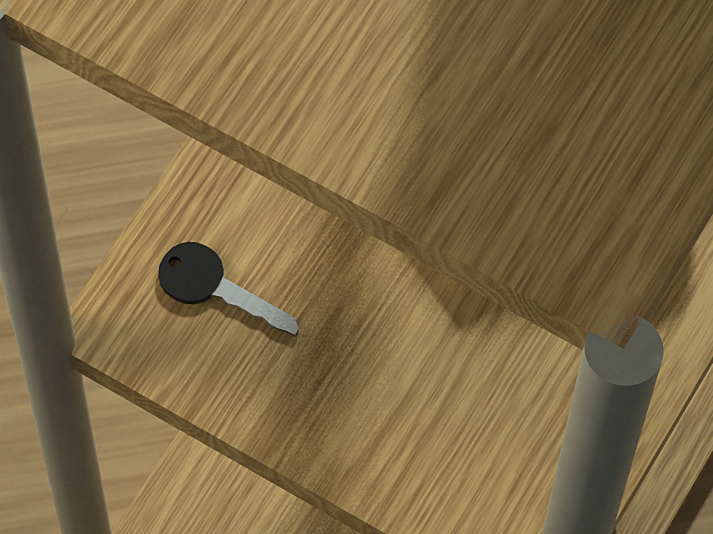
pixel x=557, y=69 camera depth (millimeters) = 693
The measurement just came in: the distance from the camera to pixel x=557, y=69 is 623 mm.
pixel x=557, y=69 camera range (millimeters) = 623
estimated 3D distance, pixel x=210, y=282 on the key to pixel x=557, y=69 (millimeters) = 210
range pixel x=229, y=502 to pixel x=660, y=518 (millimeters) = 149
